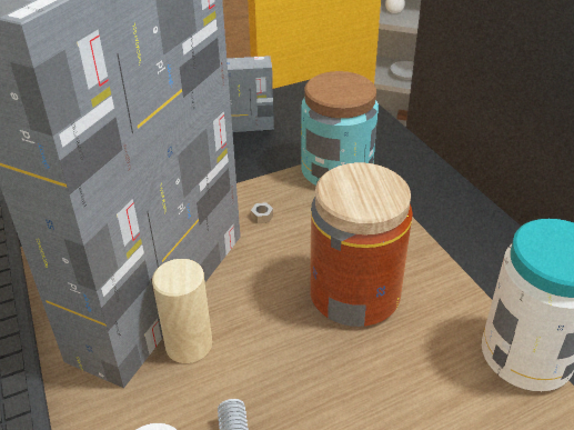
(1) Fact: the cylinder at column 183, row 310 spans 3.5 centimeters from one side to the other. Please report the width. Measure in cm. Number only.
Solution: 3.5
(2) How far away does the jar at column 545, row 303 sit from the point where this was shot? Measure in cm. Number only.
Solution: 42.1
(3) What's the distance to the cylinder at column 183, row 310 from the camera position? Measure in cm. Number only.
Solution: 45.9
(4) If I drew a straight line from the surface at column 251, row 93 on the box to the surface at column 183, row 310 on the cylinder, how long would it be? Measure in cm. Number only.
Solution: 32.8
